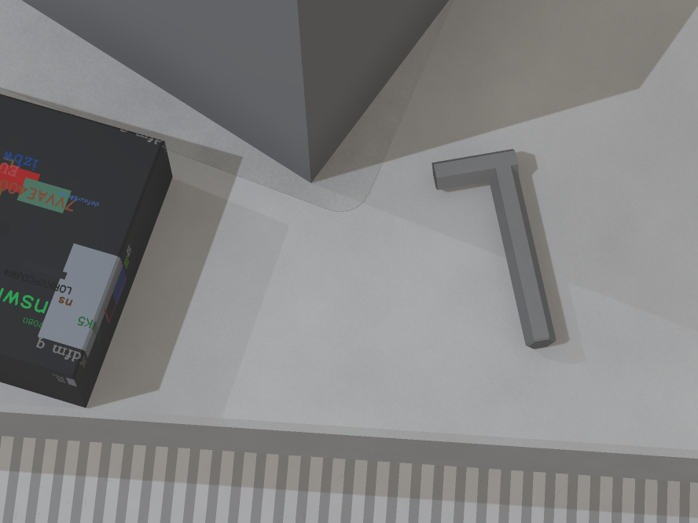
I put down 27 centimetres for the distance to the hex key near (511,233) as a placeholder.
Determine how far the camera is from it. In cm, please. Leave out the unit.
65.5
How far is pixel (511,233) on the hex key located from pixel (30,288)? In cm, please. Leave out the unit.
14.3
